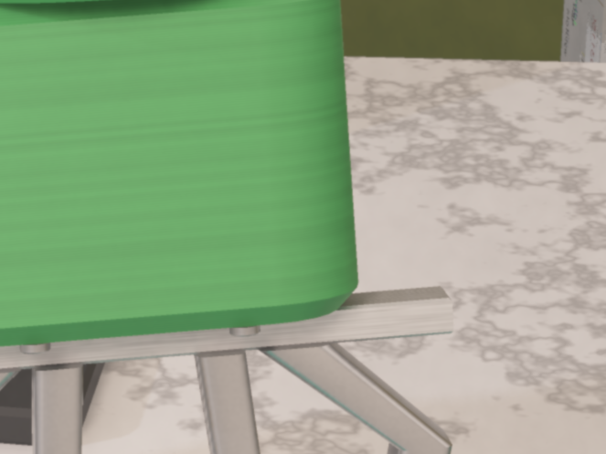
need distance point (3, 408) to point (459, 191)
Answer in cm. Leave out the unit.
24.3

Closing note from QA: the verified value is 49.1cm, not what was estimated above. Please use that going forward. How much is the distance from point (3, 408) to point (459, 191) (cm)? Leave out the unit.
49.1

